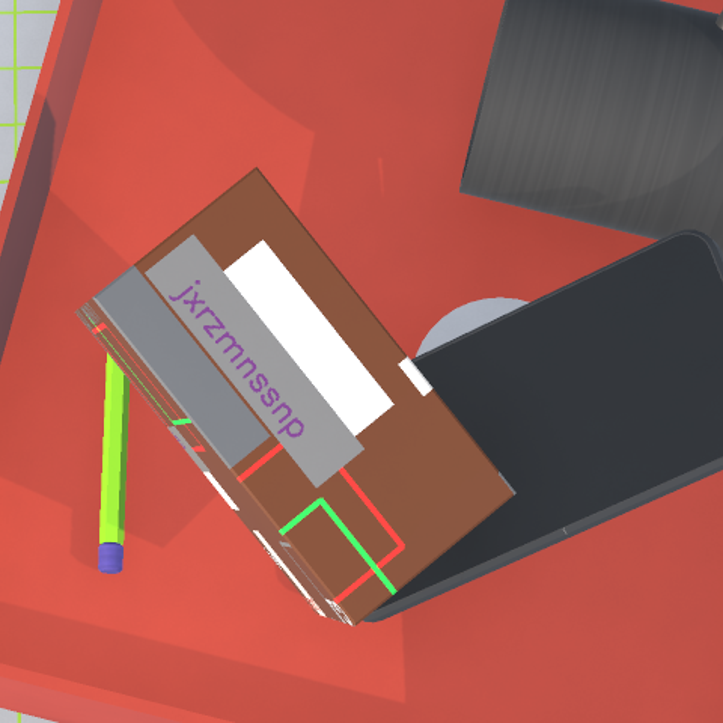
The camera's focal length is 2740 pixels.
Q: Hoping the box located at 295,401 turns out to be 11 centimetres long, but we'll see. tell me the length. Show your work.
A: Distance ≈ 81.8 cm
Edge pixels: (166, 240), (427, 566)
Size in the image = √((427 - 166)² + (566 - 240)²) = 418 px
Real size = distance · size in the image / focal length = 81.8 · 418 / 2740 = 12.5 cm
